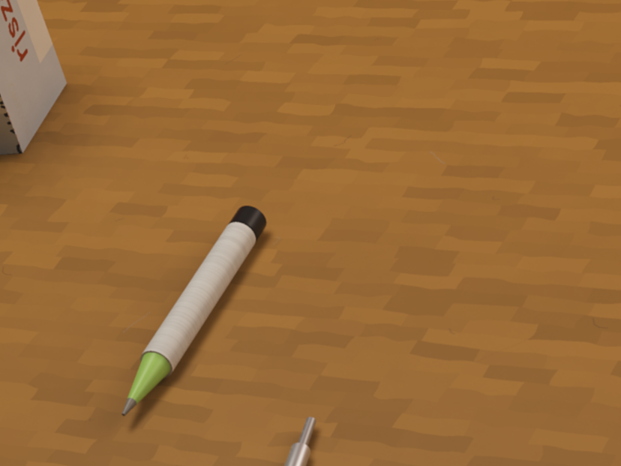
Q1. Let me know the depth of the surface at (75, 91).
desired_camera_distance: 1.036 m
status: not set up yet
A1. Estimated at 1.184 m.

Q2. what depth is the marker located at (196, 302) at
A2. The depth is 0.978 m.

